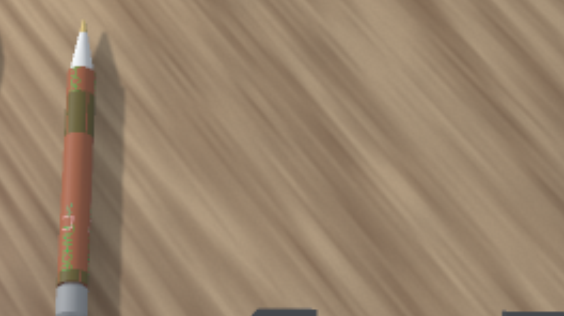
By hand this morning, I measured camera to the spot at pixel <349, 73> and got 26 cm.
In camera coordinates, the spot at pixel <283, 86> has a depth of 26 cm.
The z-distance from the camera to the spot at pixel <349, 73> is 26 cm.
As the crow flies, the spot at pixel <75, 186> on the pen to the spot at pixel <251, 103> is 5 cm.
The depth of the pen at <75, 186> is 24 cm.
